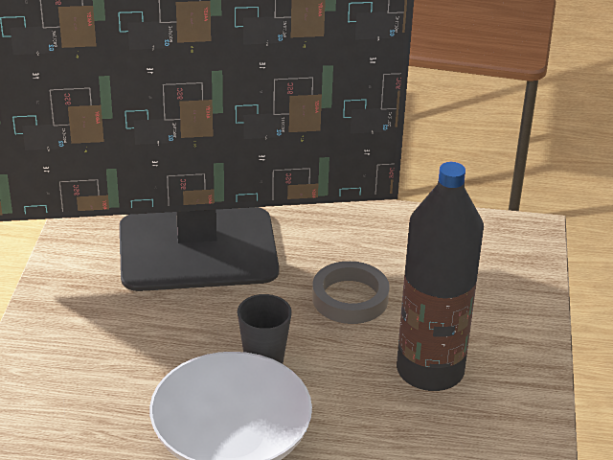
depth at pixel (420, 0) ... 11.5 ft
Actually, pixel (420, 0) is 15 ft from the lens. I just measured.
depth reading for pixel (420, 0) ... 15 ft
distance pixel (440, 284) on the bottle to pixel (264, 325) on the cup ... 1.1 ft
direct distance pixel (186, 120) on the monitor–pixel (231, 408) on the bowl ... 1.7 ft
